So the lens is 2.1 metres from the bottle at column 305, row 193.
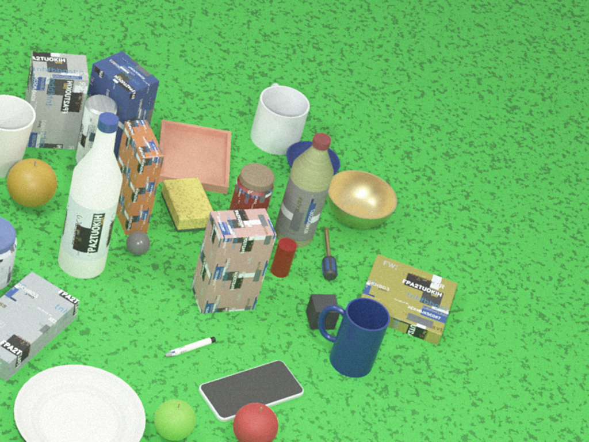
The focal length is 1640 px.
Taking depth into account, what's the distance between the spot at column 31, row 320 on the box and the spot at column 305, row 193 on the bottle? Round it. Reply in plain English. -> Straight-line distance, the spot at column 31, row 320 on the box to the spot at column 305, row 193 on the bottle: 0.4 metres.
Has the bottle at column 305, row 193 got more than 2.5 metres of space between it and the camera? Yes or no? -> No.
